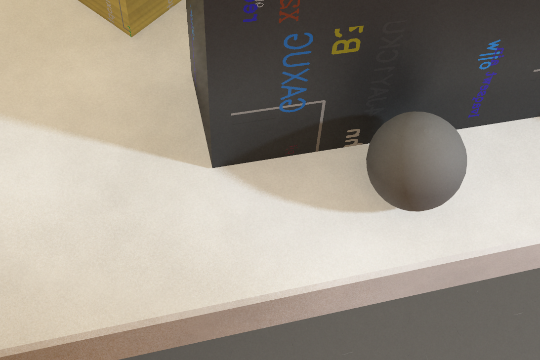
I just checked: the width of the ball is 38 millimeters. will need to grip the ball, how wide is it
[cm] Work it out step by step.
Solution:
Real span ≈ 3.8 cm (given)
There's nothing to calculate: the width is 3.8 cm.
